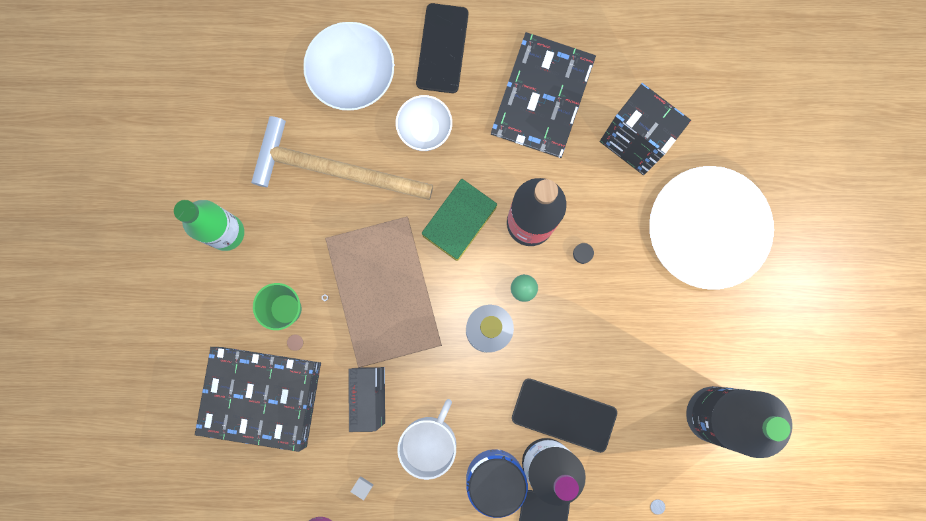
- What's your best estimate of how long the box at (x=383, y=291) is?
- 21 centimeters
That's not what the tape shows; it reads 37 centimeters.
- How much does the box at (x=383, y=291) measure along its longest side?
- 37 centimeters
